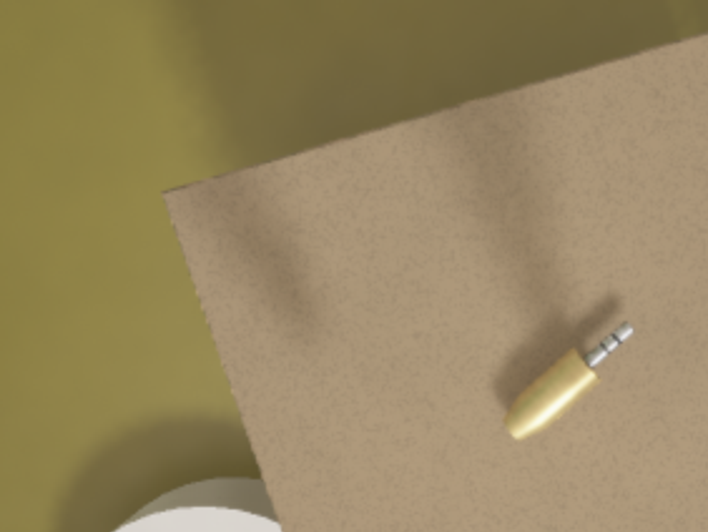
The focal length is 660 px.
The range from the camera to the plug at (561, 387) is 144 millimeters.
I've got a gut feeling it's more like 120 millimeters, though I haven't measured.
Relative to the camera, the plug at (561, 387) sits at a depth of 144 millimeters.
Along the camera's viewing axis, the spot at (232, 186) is 169 millimeters out.
